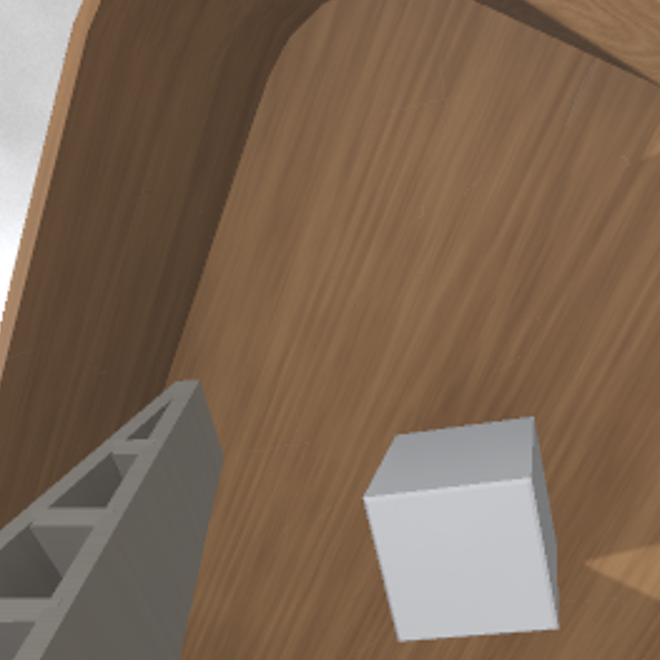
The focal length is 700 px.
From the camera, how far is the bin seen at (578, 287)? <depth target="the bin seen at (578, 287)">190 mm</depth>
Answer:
190 mm
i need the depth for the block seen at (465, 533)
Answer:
Around 171 mm
